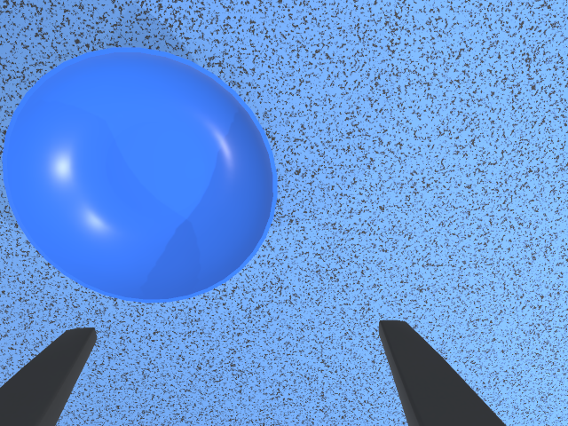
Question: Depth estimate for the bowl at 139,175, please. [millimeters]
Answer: 372

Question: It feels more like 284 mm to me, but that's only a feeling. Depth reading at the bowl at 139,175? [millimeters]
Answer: 372

